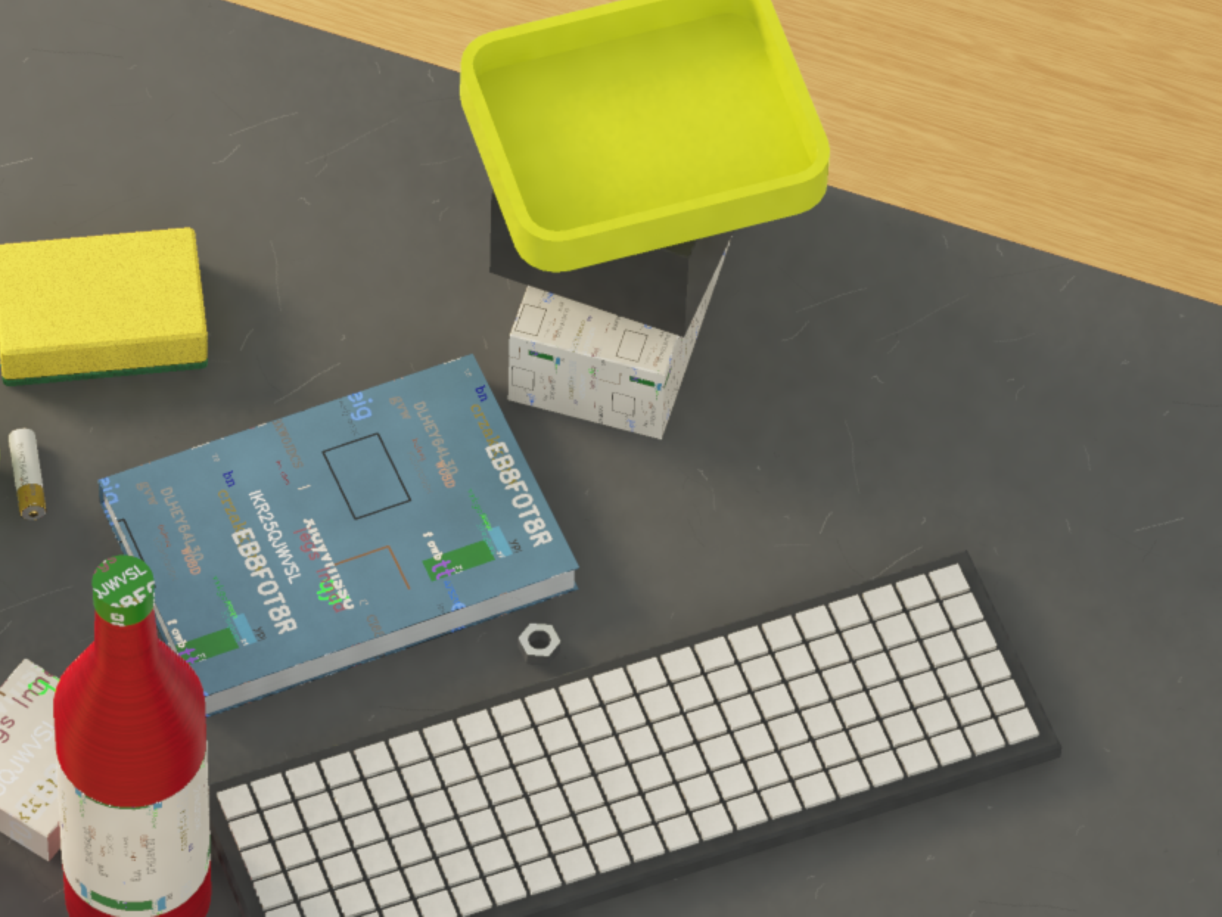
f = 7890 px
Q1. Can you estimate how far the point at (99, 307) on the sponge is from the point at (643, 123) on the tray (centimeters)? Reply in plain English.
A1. That's roughly 31 centimetres.

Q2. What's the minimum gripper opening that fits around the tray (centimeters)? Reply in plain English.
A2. Looks like 18 centimetres.

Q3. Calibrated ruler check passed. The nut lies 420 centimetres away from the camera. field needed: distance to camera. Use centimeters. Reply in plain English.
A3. It's 420 centimetres.

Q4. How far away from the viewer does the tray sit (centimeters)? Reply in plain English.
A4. 423 centimetres from the camera.

